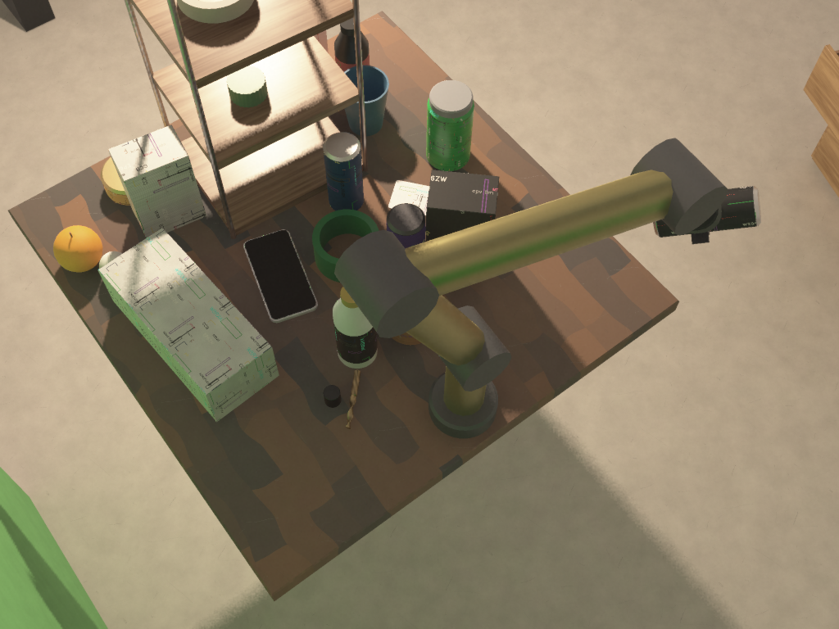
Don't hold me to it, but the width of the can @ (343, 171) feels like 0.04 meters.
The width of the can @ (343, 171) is 0.05 meters.
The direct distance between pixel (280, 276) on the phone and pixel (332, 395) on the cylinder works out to 0.22 meters.
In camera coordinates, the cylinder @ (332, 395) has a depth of 1.34 meters.
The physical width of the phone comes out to 0.07 meters.
